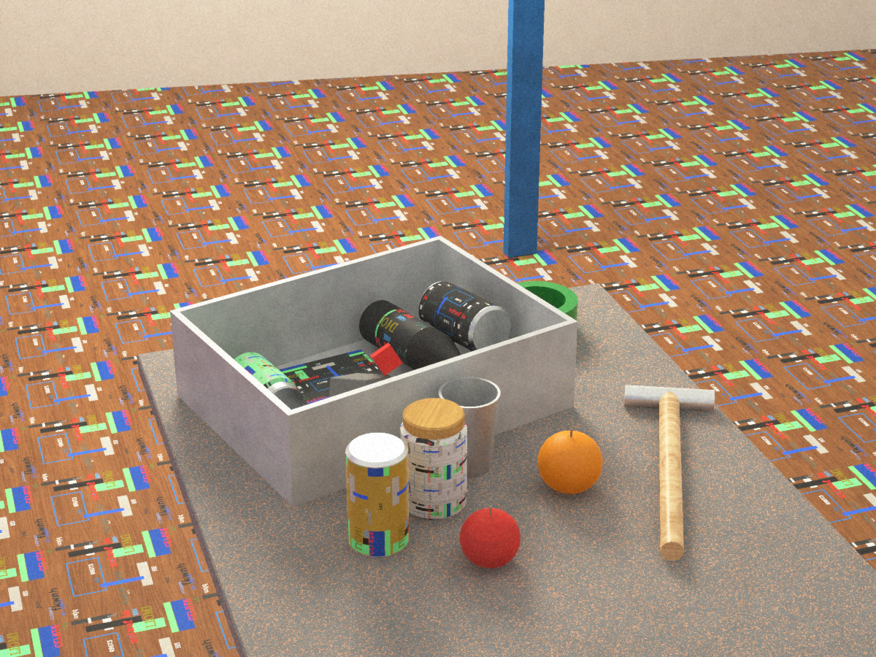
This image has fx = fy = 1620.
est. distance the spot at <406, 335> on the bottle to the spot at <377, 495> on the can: 0.4 m
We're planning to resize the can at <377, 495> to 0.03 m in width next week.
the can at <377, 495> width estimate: 0.06 m
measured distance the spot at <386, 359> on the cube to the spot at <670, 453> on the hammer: 0.36 m
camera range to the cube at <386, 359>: 1.97 m
